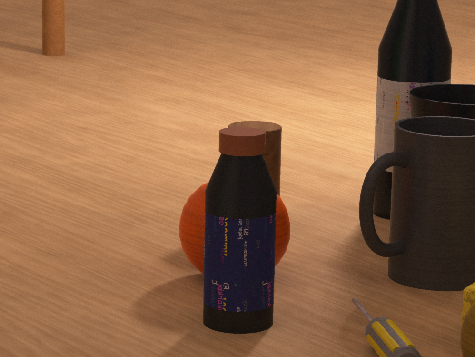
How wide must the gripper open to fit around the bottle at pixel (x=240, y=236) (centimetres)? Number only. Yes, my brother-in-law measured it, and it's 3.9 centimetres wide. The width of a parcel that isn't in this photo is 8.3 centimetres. 3.9
